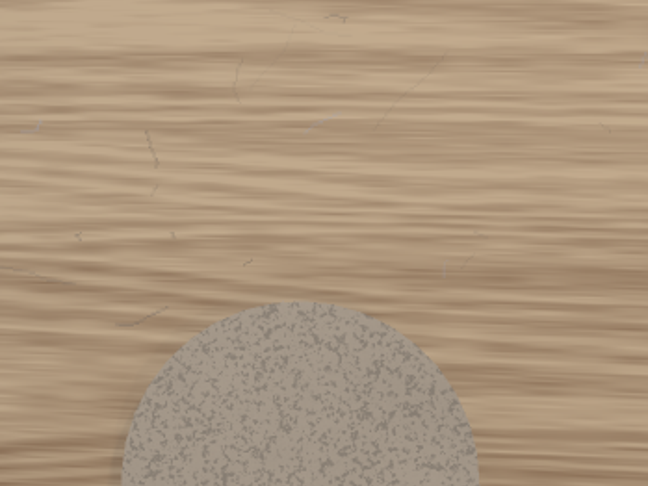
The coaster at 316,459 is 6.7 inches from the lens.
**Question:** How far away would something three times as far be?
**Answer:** 20.1 inches.

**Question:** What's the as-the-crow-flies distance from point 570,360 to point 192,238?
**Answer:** 2.8 inches.

